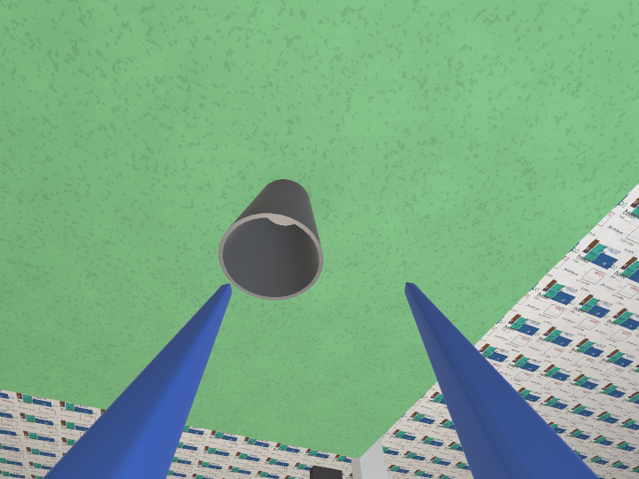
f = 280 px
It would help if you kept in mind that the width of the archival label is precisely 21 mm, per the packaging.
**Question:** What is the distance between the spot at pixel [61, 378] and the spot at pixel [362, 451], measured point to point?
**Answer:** 528 mm.

